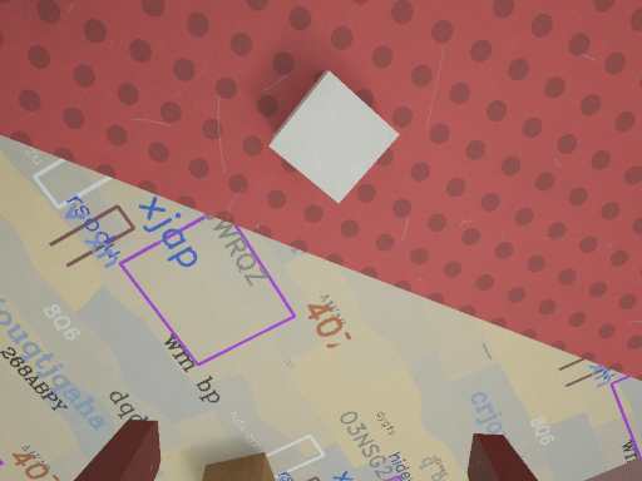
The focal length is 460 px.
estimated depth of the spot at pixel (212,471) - 276 millimeters.
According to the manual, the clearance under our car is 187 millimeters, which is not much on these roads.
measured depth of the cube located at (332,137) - 183 millimeters.
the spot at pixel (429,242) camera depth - 239 millimeters.
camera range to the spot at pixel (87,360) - 256 millimeters.
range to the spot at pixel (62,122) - 213 millimeters.
